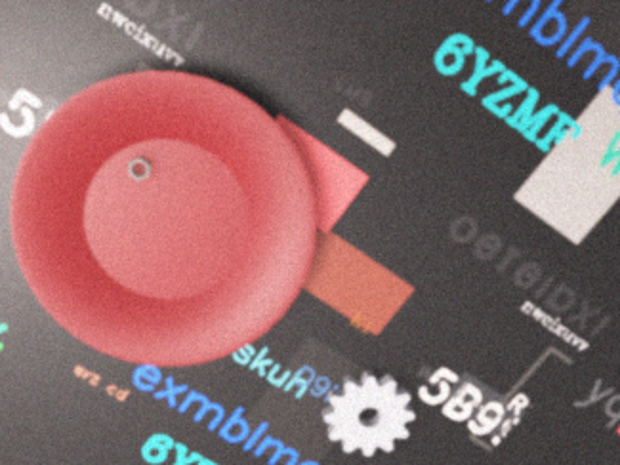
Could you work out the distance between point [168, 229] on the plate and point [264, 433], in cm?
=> 13 cm
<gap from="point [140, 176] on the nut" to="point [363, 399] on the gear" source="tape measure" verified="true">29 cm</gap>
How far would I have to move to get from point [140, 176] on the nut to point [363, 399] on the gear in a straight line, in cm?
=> 29 cm
